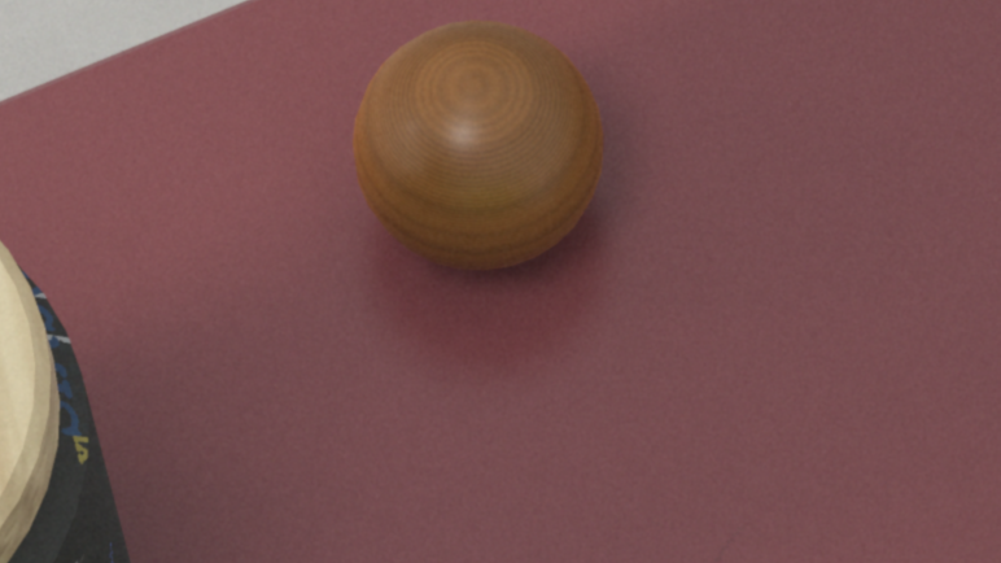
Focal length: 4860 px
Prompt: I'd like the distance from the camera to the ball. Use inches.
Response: ~31.6 in

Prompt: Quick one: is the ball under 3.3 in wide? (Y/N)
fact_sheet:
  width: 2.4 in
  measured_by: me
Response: Y

